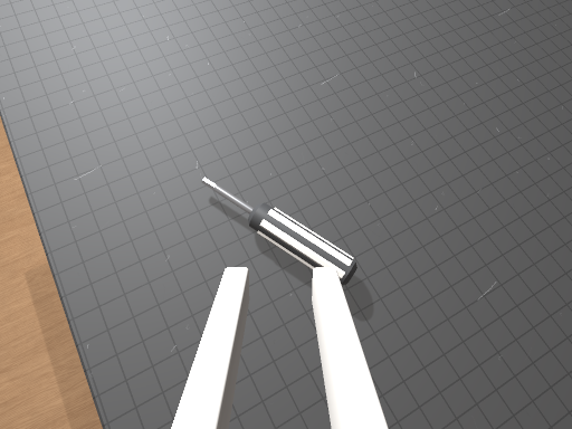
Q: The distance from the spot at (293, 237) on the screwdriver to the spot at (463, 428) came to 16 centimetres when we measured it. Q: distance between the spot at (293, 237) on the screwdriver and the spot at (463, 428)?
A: In the real scene, the spot at (293, 237) on the screwdriver and the spot at (463, 428) are separated by 16 centimetres, point to point.
